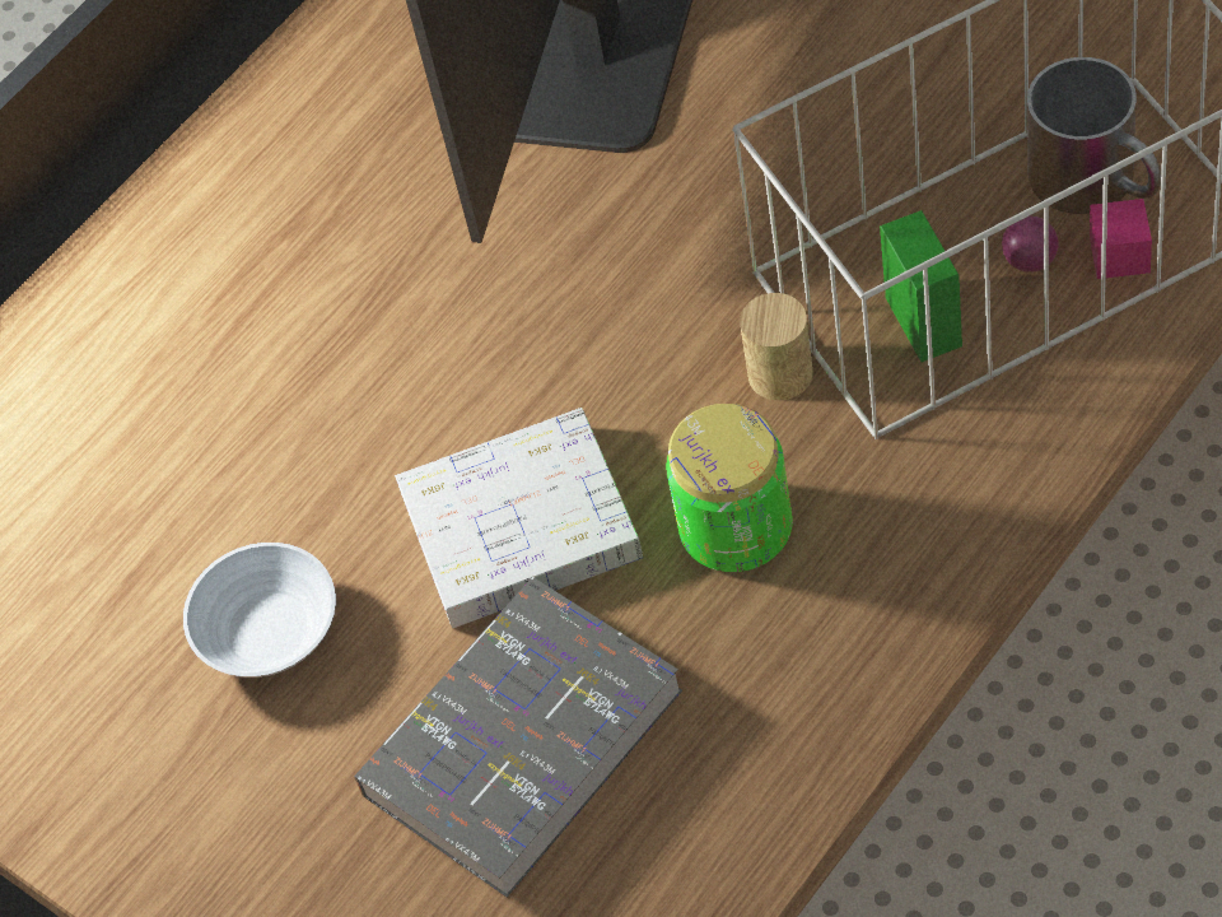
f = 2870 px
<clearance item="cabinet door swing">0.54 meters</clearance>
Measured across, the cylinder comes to 0.05 meters.
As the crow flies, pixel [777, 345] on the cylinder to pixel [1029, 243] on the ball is 0.22 meters.
